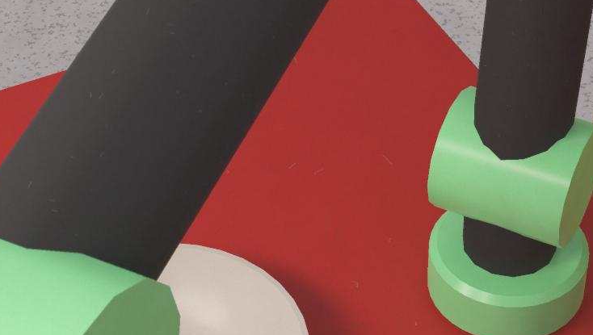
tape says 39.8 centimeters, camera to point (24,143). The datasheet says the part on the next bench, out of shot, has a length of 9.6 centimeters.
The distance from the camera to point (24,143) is 39.8 centimeters.
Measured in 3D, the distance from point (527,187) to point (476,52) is 143.7 centimeters.
